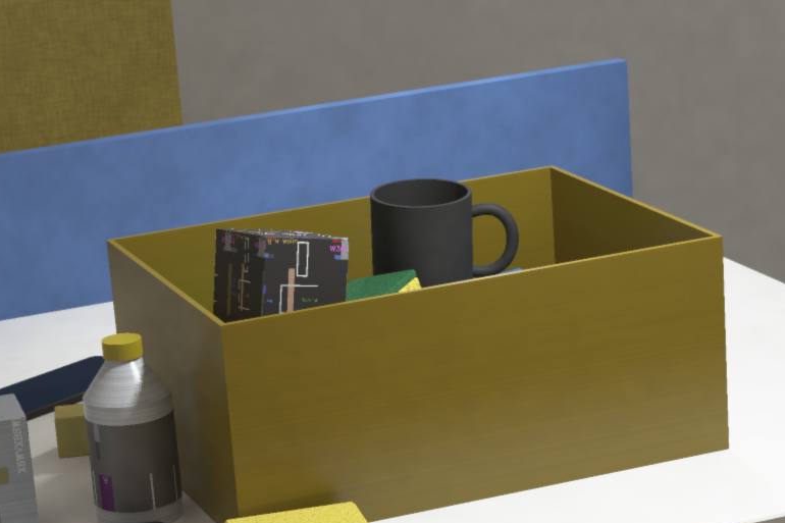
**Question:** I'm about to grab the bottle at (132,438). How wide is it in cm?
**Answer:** 7

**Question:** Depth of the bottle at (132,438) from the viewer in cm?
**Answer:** 193

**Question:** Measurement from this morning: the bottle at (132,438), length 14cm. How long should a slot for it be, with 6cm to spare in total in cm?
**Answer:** 20

